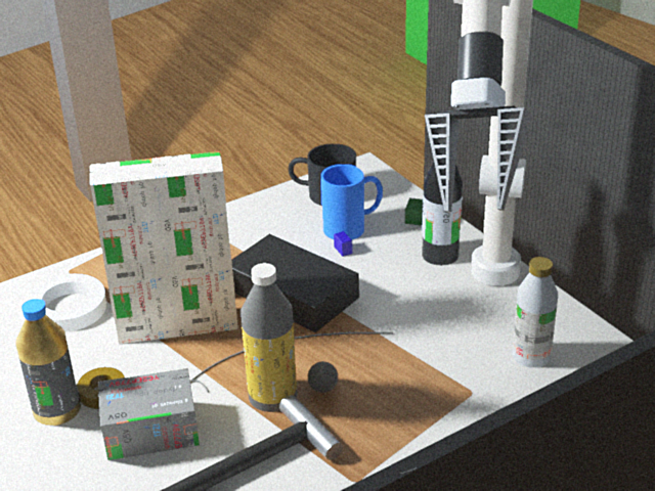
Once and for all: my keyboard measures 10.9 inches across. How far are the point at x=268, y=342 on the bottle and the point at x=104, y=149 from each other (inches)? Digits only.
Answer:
79.8
